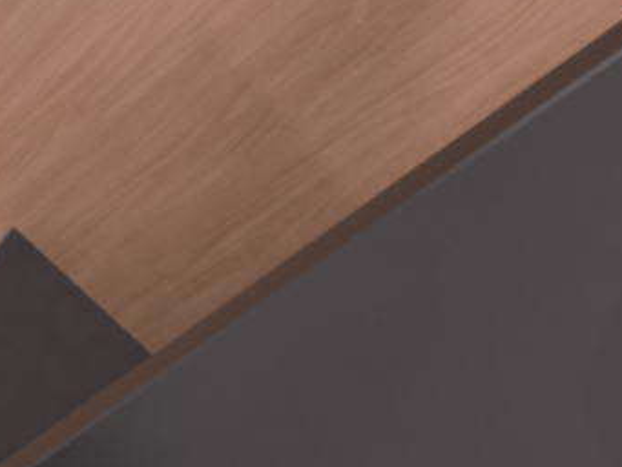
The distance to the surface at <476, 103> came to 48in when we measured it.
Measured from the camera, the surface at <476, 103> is 48in away.
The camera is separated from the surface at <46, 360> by 47in.
